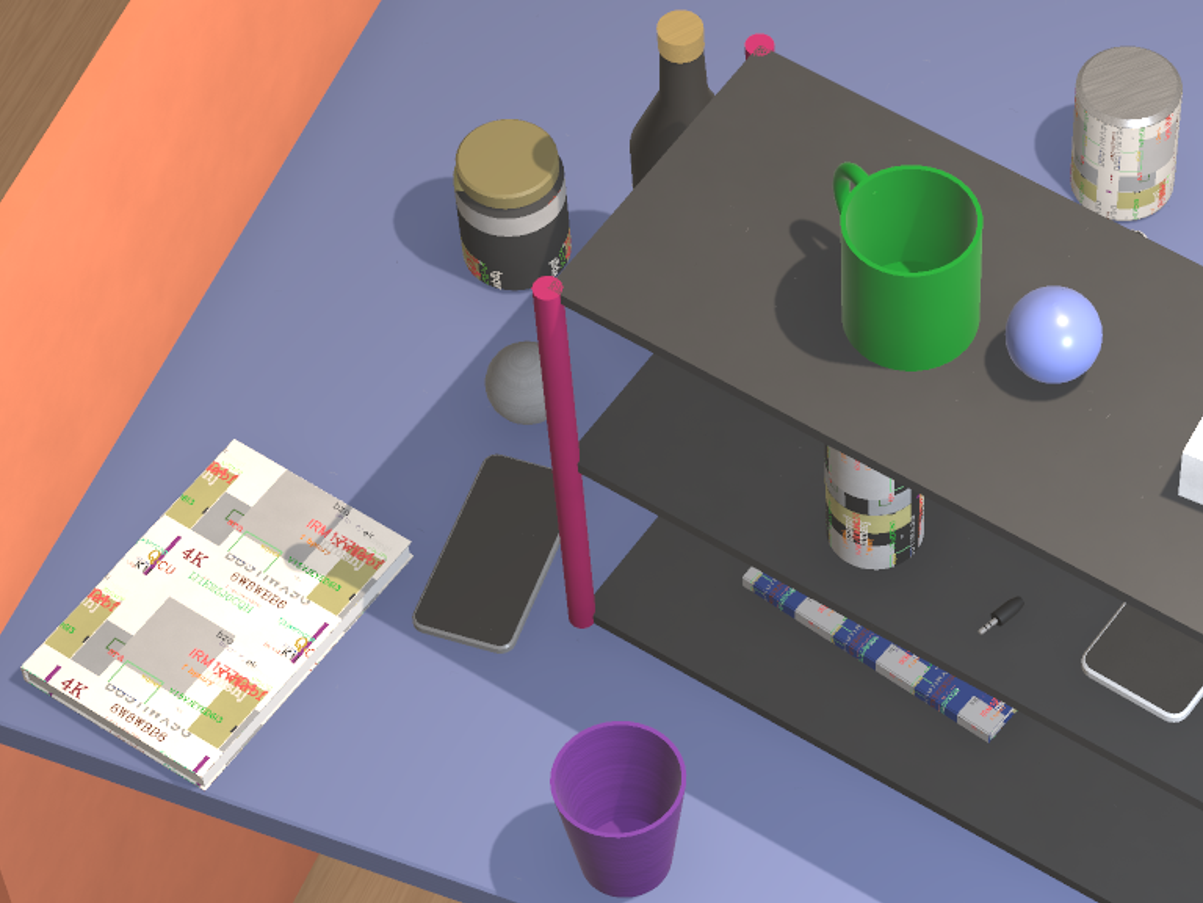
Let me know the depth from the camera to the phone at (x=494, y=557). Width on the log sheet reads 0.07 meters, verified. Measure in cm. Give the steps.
Physical size = 7.0 cm, as given
Edges: (450, 534), (544, 576)
Apparent size = sqrt((544 - 450)^2 + (576 - 534)^2) = 103 px
Focal length: about 4250 px
Distance from the camera = focal length * physical size / apparent size = 4250 * 7.0 / 103 = 288.8 cm
